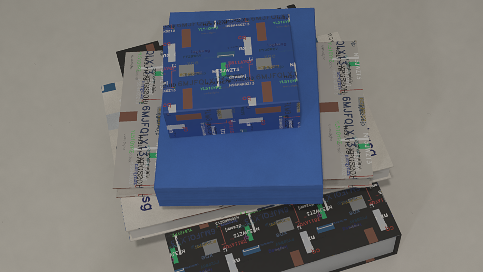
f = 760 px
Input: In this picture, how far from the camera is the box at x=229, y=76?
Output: 0.494 m.
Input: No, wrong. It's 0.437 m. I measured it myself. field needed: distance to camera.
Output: 0.437 m.
